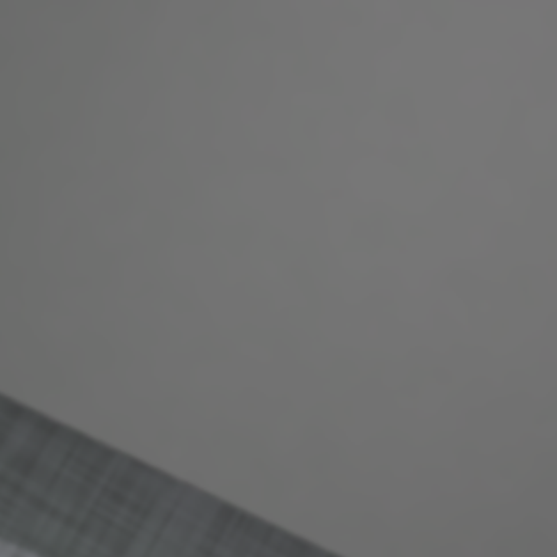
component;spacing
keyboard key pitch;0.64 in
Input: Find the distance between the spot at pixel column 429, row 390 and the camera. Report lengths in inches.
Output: 6 in
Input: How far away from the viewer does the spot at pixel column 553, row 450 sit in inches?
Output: 6 in
